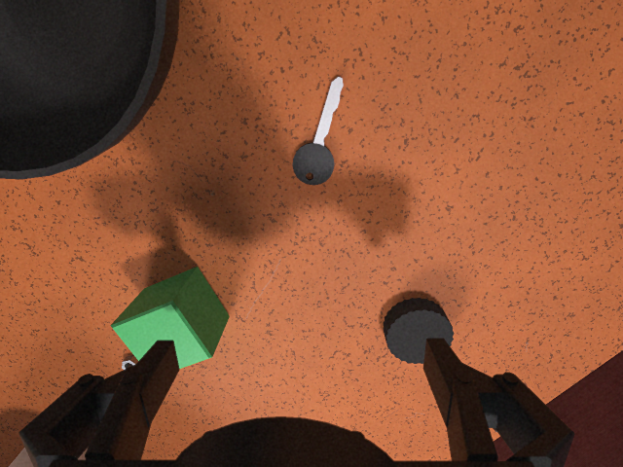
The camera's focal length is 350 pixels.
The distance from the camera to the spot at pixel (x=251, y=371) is 230 mm.
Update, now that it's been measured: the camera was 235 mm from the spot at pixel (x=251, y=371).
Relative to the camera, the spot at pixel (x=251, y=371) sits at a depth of 235 mm.
